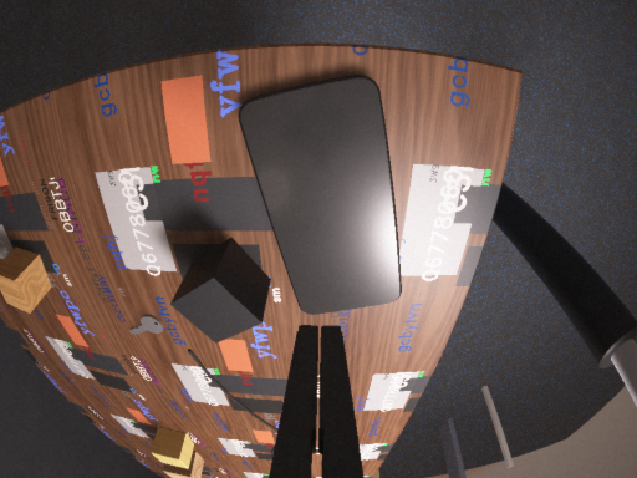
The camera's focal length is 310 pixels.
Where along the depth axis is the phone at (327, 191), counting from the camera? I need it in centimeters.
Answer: I'd estimate 17.7 centimetres.
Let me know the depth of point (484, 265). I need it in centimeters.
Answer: Depth: 128.5 centimetres.
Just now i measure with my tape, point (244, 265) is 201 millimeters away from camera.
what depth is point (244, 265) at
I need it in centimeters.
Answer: 20.1 centimetres.
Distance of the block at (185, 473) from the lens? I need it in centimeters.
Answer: It's 41.6 centimetres away.
